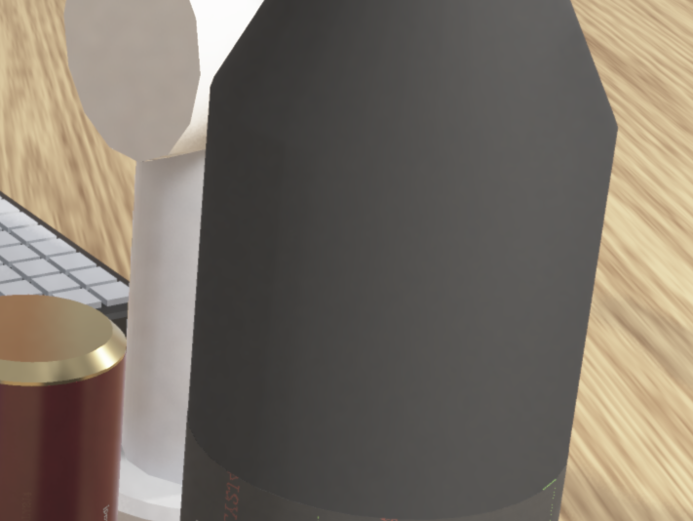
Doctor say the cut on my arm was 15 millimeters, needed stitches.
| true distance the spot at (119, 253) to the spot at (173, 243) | 316 millimeters. |
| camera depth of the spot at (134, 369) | 641 millimeters. |
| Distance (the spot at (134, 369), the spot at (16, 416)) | 148 millimeters. |
